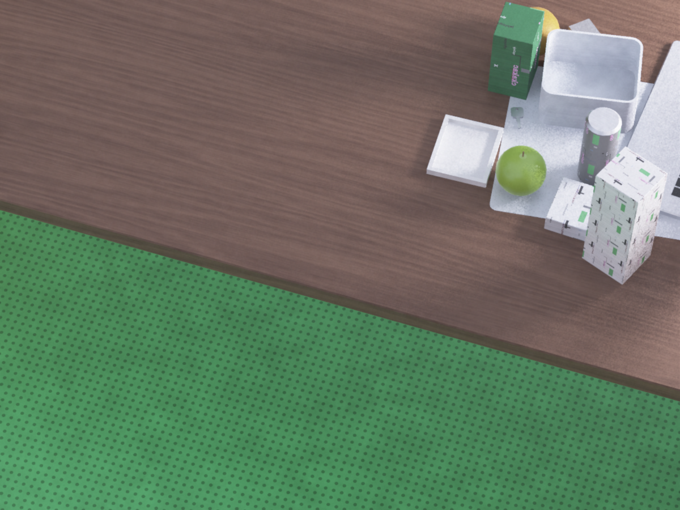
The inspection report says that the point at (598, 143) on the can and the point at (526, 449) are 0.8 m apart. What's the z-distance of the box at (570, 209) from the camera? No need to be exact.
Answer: The depth is 3.4 m.
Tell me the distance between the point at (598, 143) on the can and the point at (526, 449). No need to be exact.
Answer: It comes to 0.8 m.
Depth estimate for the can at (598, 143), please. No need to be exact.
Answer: The camera is 3.3 m from the can at (598, 143).
